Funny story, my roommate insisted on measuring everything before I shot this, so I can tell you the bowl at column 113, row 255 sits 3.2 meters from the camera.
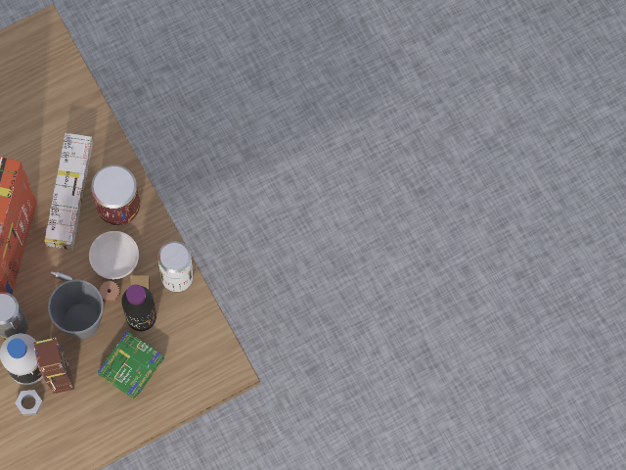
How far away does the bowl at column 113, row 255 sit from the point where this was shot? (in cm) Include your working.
Distance ≈ 320.0 cm (your figure)
No estimate is needed, so the answer is 320.0 cm.
